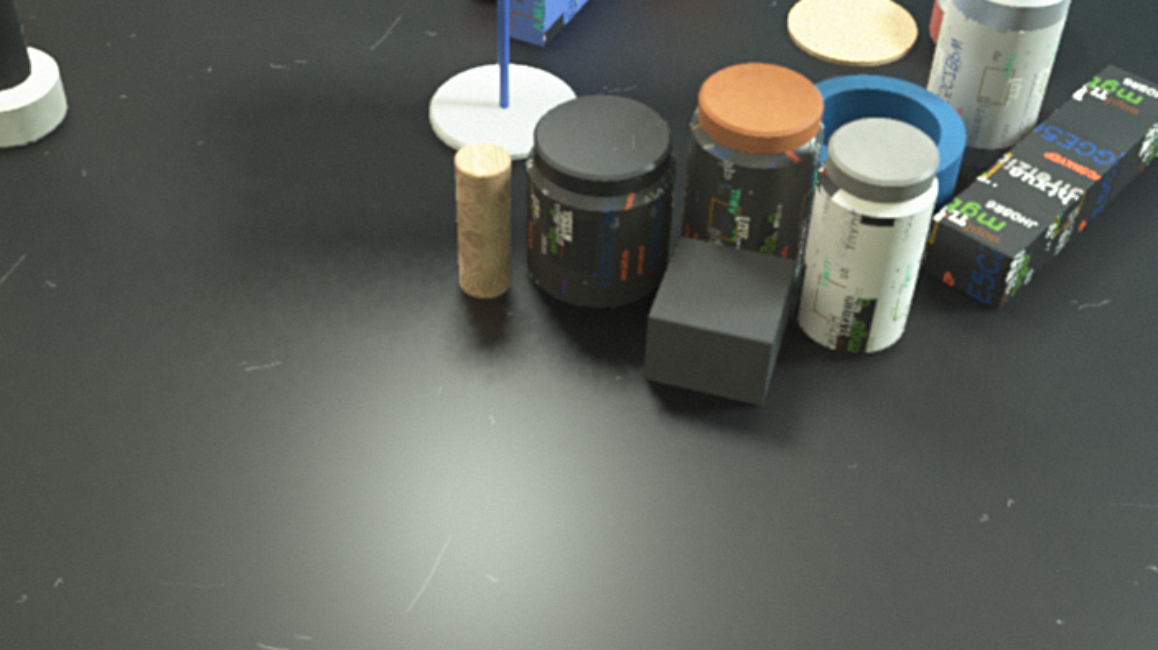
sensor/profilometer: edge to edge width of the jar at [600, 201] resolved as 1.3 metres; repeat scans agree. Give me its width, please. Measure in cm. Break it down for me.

1.3 metres can't be right, so I'll go by the picture.
Depth: about 83.0 cm
Endpoints: (528, 200), (673, 203)
Apparent size = sqrt((673 - 528)^2 + (203 - 200)^2) = 145 px
Focal length: about 1540 px
True size = depth * apparent size / focal length = 83.0 * 145 / 1540 = 7.8 cm
